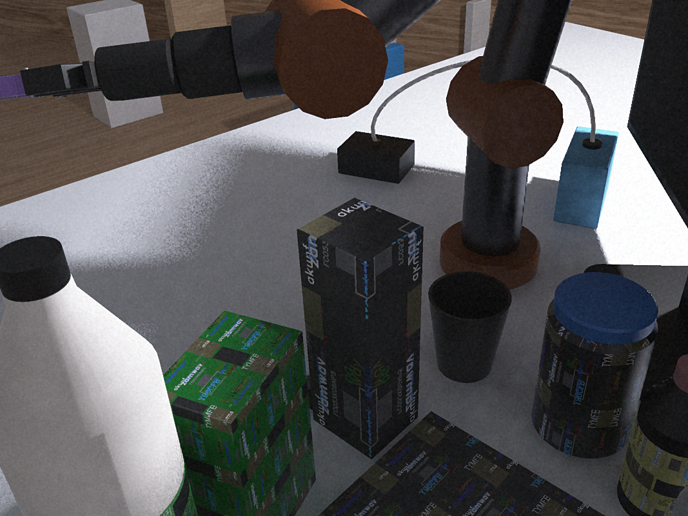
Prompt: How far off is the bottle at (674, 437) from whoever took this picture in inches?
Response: 18.9

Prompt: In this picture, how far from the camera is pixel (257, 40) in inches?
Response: 22.2

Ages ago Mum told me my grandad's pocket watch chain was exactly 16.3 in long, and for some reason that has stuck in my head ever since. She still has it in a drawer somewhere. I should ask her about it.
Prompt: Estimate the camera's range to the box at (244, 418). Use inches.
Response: 17.4

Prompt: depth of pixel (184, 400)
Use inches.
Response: 17.5

